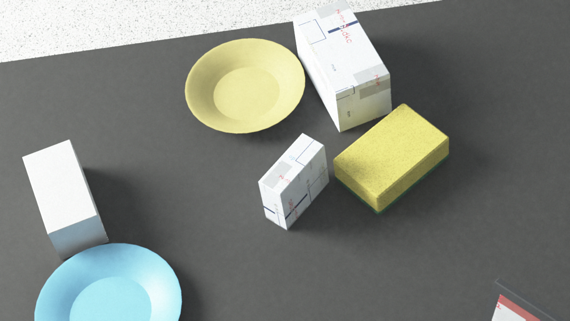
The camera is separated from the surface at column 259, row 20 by 2.55 m.
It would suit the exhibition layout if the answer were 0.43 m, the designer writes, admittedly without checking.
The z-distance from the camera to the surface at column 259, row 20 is 2.55 m.
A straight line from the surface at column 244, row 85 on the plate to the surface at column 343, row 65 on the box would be 0.15 m long.
